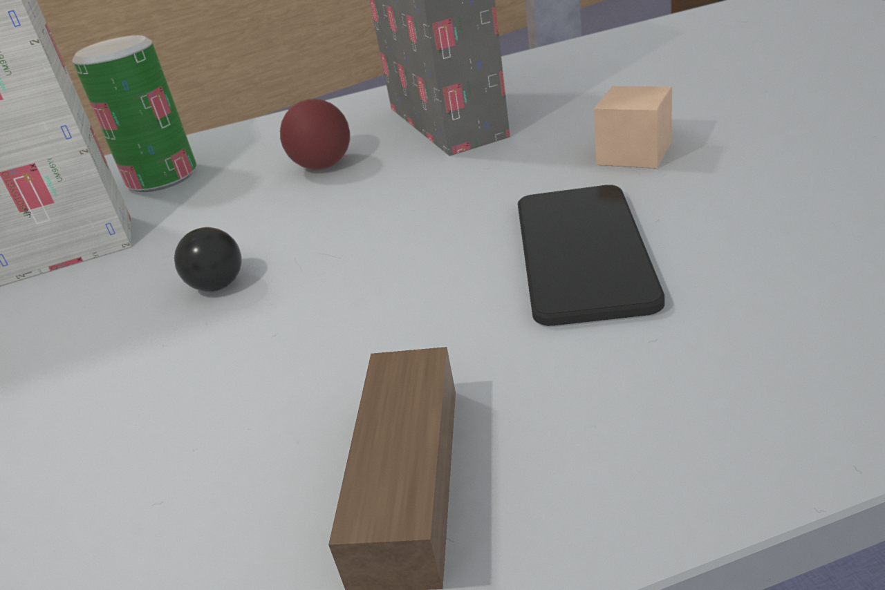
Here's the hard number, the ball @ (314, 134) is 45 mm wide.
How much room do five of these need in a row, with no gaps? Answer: 225 mm
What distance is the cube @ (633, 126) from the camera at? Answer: ~426 mm
